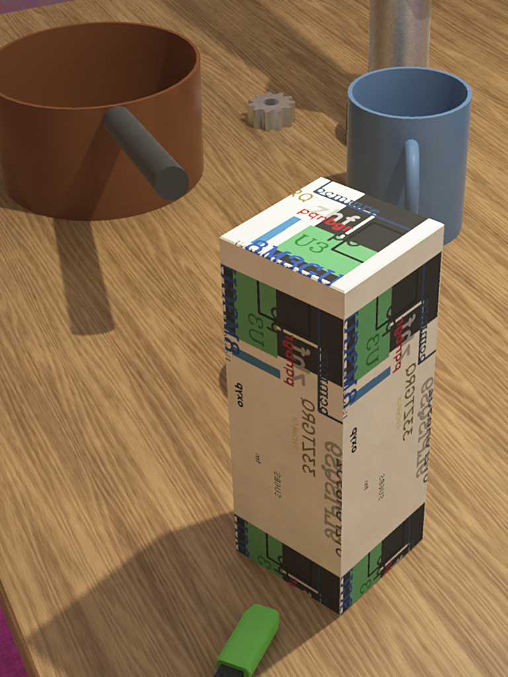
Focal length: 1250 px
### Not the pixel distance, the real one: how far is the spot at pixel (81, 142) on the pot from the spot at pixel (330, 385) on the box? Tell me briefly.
~43.7 cm

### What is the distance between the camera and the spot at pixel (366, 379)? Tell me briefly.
55.9 cm or so.

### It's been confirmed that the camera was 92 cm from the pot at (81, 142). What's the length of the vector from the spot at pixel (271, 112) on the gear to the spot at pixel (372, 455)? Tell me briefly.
54.3 cm

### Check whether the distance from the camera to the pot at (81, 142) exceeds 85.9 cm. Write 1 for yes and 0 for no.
1

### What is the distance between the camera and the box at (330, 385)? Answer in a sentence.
That's 55 cm.

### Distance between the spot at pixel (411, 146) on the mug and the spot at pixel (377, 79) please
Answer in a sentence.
I get 9.4 cm.

